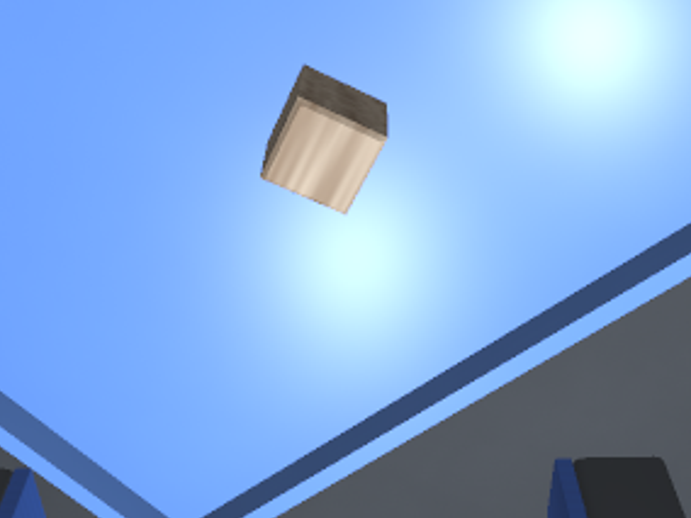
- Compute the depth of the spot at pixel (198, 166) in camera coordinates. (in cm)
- about 29.1 centimeters
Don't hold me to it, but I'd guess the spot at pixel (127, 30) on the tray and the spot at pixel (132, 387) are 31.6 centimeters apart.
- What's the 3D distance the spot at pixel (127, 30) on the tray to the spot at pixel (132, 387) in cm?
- about 13 centimeters
